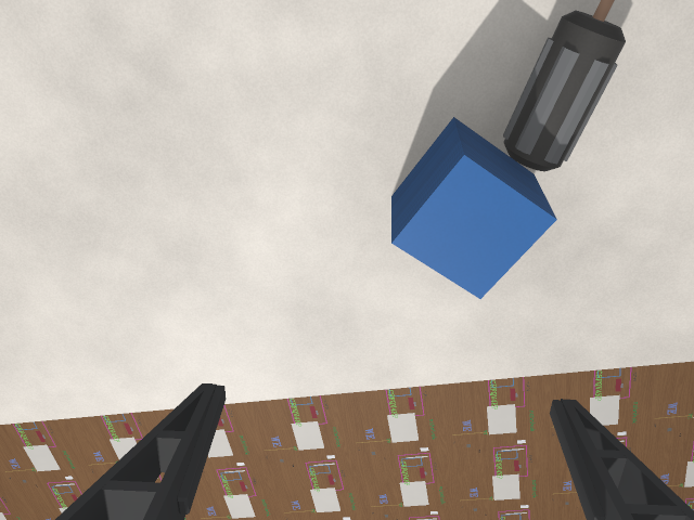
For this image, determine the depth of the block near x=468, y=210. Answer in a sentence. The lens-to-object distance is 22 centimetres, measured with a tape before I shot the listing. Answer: The range from the camera to the block near x=468, y=210 is 22 centimetres.
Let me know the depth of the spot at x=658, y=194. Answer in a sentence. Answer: The z-distance from the camera to the spot at x=658, y=194 is 25.6 centimetres.
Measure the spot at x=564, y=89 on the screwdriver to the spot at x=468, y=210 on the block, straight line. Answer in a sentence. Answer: A string stretched from the spot at x=564, y=89 on the screwdriver to the spot at x=468, y=210 on the block would measure 5.2 centimetres.
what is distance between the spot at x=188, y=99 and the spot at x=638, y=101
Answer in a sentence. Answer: The direct distance between the spot at x=188, y=99 and the spot at x=638, y=101 works out to 17.2 centimetres.
